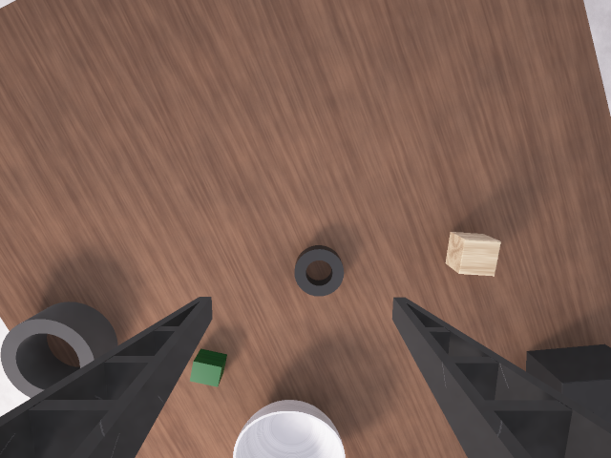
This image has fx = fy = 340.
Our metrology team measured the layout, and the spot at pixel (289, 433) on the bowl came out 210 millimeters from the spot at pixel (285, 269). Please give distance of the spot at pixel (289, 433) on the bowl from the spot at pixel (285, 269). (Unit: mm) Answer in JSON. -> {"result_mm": 210}
